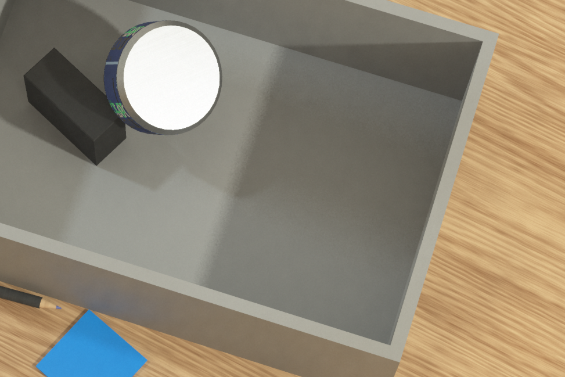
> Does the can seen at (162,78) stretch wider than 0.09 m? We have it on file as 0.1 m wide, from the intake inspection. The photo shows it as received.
Yes.
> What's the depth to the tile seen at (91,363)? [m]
1.74 m.
